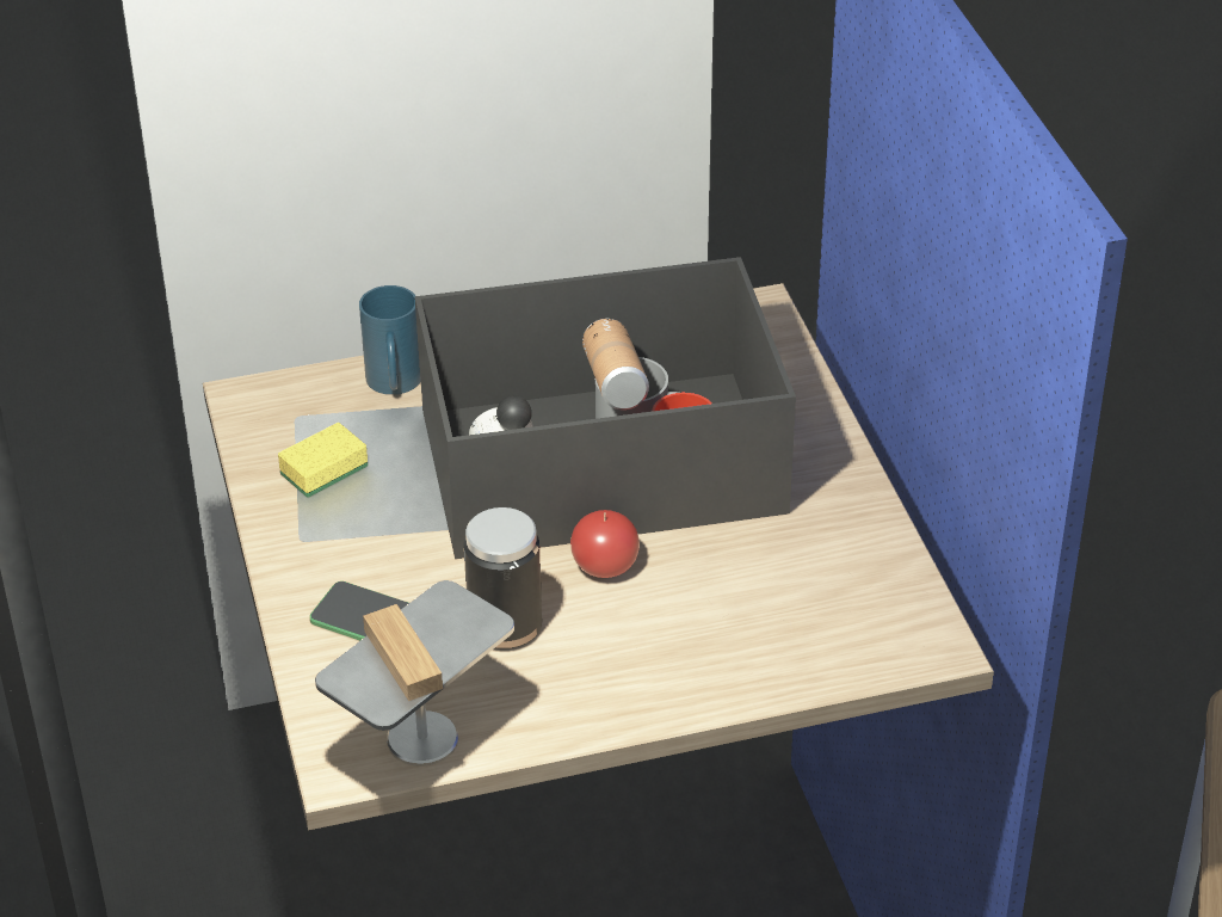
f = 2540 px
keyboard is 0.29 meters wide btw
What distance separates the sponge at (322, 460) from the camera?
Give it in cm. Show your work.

Actual size: about 9.4 cm
Edges: (287, 478), (360, 440)
Size in pixels = sqrt((360 - 287)^2 + (478 - 440)^2) = 82 px
Distance from the camera = focal length * actual size / size in pixels = 2540 * 9.4 / 82 = 291.2 cm
